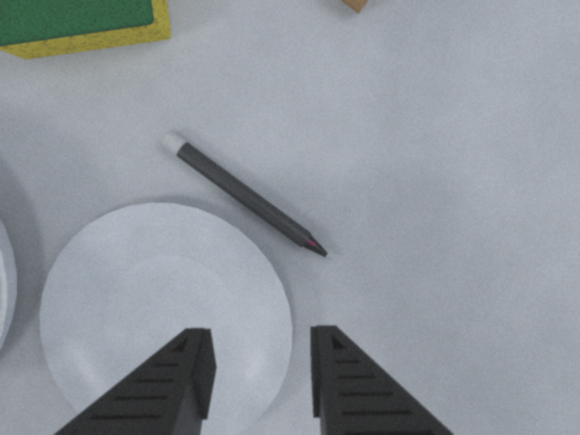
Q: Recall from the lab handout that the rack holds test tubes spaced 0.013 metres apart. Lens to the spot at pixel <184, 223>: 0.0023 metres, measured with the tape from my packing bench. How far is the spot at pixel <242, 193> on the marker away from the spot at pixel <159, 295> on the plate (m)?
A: 0.089 metres.
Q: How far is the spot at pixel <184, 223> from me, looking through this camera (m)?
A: About 0.272 metres, going by the photo. Is 0.0023 metres a typo?
